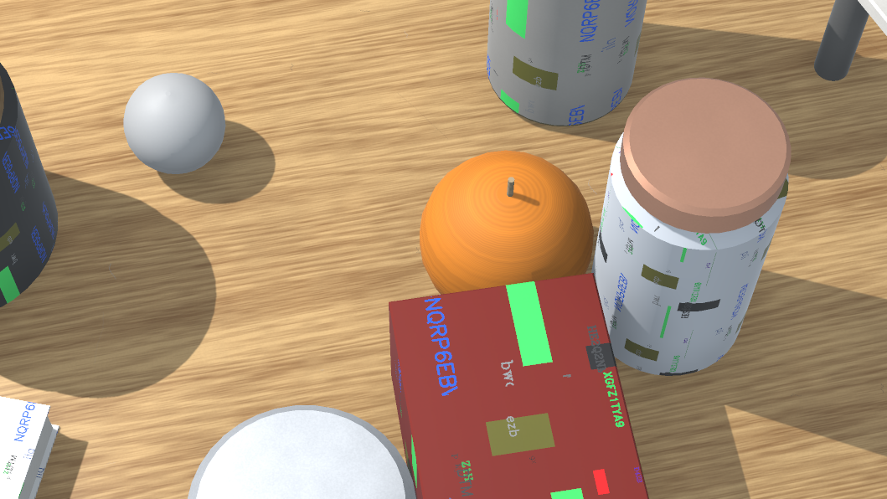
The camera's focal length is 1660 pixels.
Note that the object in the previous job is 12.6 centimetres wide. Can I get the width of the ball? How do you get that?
Distance ≈ 69.7 cm
Endpoints: (123, 123), (224, 123)
Apparent size = 224 - 123 = 101 px
Physical size = distance · apparent size / focal length = 69.7 · 101 / 1660 = 4.2 cm
